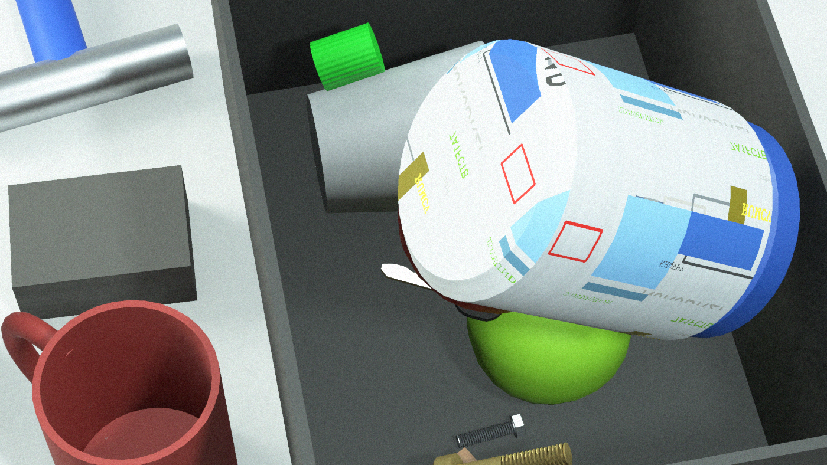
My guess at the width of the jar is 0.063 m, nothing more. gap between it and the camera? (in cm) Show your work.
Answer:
Actual span ≈ 8.4 cm
Opposite edges: (561, 321), (637, 77)
Span in the image = √((637 − 561)² + (321 − 77)²) = 256 px
Focal length ≈ 1940 px
Depth = focal length × actual span / span in the image = 1940 × 8.4 / 256 = 63.7 cm
